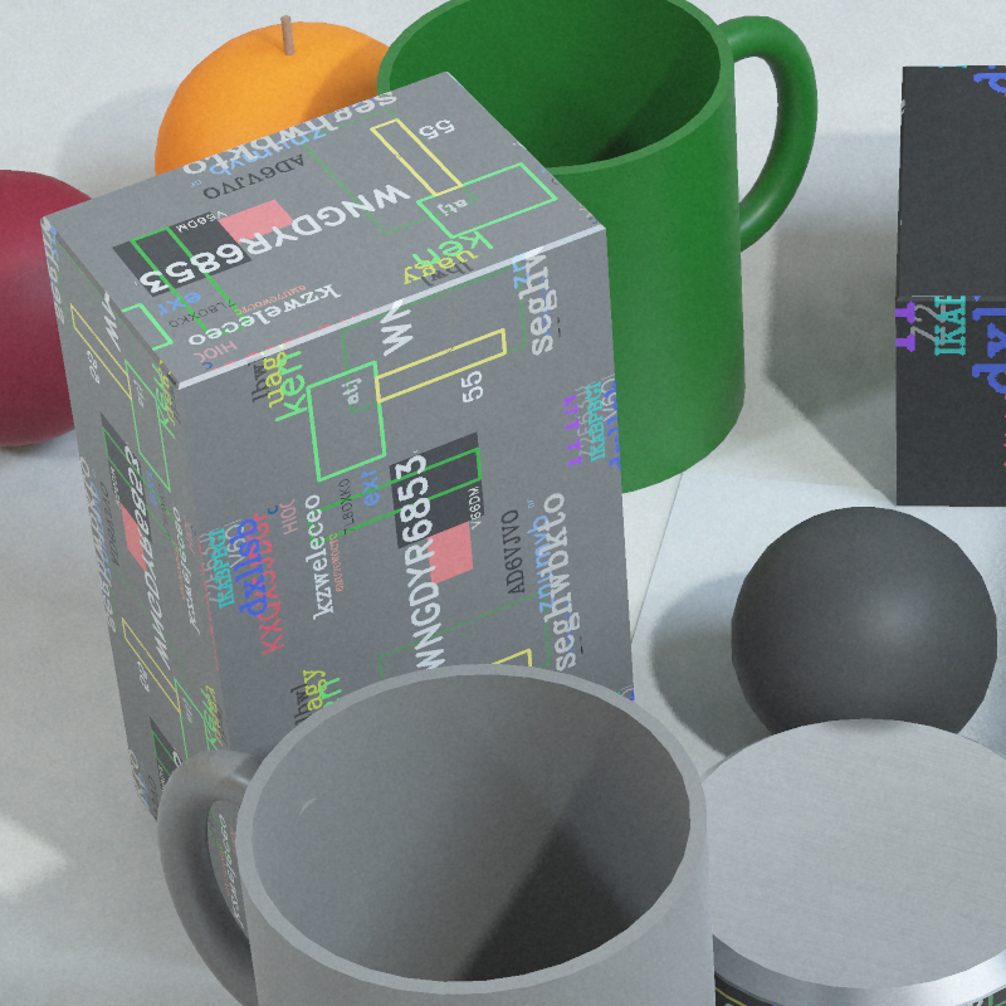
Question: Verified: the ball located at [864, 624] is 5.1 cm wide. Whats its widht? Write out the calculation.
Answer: Actual span ≈ 5.1 cm, as given
There's nothing to calculate: the width is 5.1 cm.
